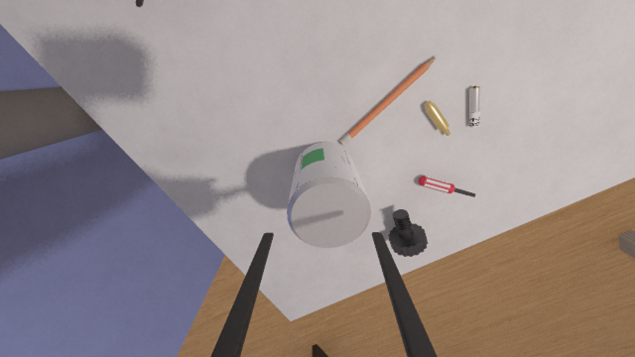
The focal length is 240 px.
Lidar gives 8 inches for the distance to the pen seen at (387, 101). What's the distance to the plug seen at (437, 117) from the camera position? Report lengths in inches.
roughly 8.1 inches
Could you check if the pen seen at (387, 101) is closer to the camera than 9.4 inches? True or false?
true
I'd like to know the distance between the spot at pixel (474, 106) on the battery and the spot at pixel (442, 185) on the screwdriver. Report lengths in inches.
roughly 2.9 inches
